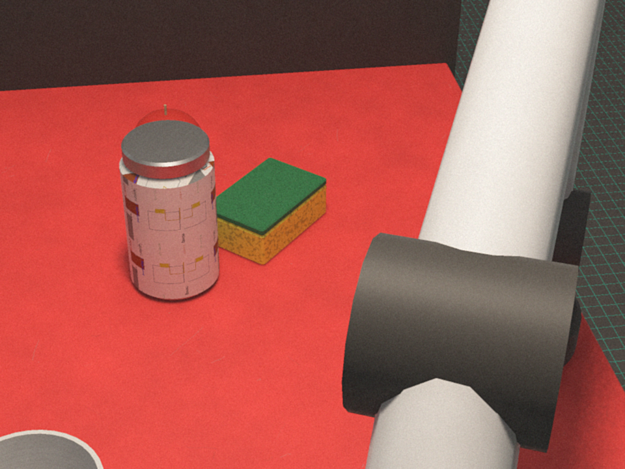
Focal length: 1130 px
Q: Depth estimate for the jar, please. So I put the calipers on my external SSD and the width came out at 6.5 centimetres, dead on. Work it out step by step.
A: Physical size ≈ 7.3 cm
Opposite edges: (124, 214), (216, 205)
Size in pixels = √((216 - 124)² + (214 - 205)²) = 92 px
Distance from the camera = focal length · physical size / size in pixels = 1130 · 7.3 / 92 = 89.7 cm
